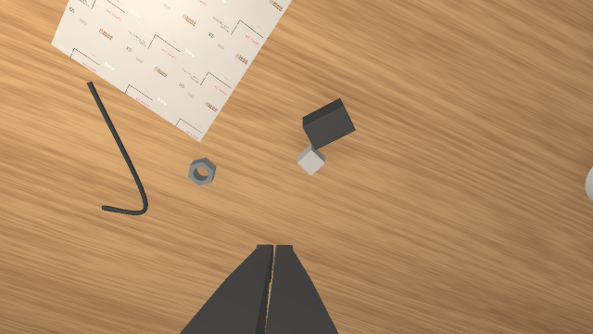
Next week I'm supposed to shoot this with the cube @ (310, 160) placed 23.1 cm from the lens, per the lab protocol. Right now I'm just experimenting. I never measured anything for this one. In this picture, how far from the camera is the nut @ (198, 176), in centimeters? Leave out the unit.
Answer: 45.9
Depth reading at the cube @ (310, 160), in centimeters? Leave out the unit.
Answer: 42.6
